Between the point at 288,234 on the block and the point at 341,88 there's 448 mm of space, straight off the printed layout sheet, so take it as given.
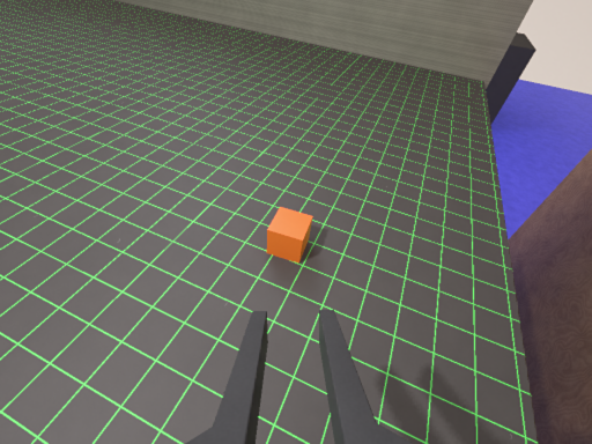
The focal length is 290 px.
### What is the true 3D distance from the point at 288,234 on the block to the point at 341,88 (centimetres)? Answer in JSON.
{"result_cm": 44.8}

